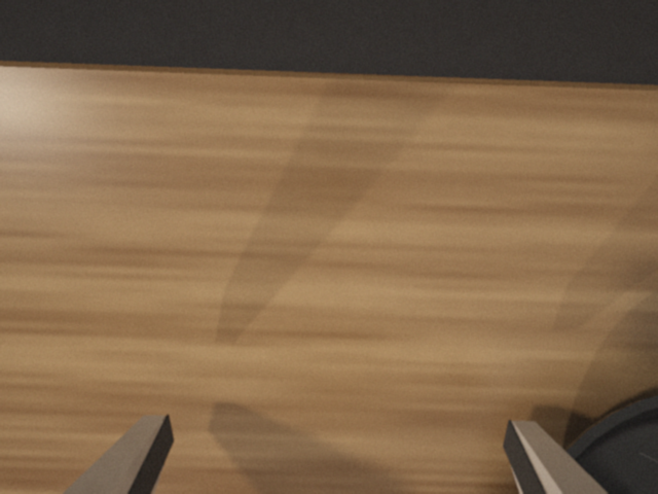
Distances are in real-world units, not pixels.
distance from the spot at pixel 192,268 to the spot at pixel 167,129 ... 37mm
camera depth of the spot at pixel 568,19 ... 511mm
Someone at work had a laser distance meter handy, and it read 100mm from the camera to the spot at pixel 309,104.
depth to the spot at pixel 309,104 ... 100mm
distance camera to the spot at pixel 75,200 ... 103mm
